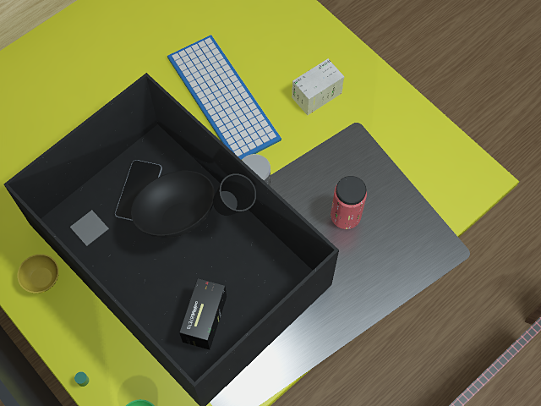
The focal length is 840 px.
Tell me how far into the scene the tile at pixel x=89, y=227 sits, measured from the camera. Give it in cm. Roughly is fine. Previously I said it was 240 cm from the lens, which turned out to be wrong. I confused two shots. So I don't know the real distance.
197
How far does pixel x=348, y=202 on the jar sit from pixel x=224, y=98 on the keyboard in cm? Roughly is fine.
47
